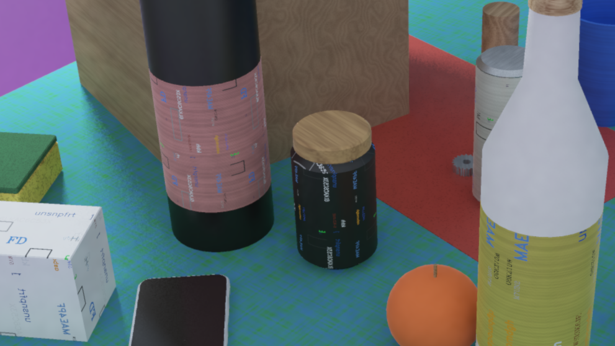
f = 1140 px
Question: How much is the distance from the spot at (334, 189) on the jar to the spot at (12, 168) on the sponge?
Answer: 0.31 metres

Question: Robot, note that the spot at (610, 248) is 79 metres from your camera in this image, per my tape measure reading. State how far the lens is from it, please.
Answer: I think there's been a mix-up: it looks like 0.915 metres, not 79 metres.

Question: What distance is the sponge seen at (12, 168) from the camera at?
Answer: 0.996 metres

